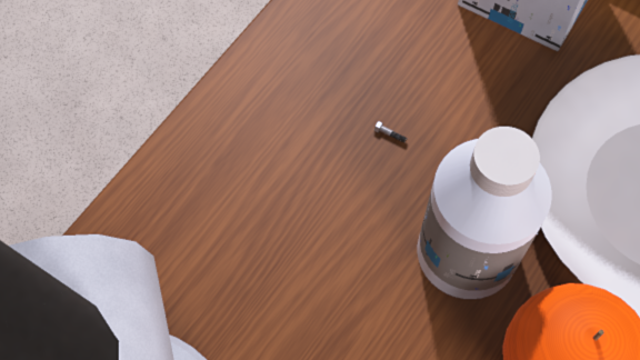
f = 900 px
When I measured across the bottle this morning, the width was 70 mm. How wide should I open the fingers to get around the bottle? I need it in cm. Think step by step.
True size ≈ 7.0 cm (from the question)
There's nothing to calculate: the width is 7.0 cm.
